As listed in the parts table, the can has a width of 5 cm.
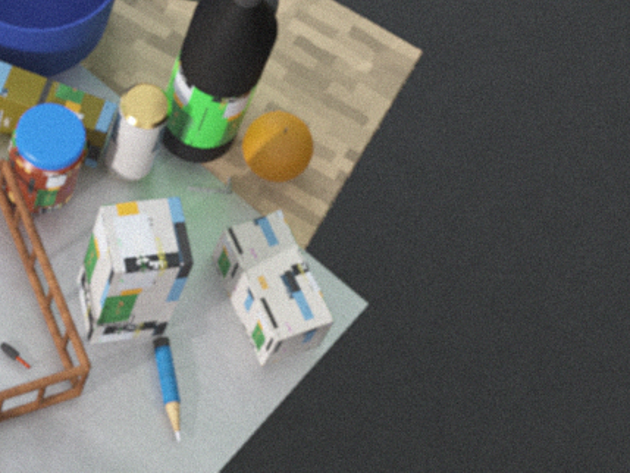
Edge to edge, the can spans 5 cm.
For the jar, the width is 8 cm.
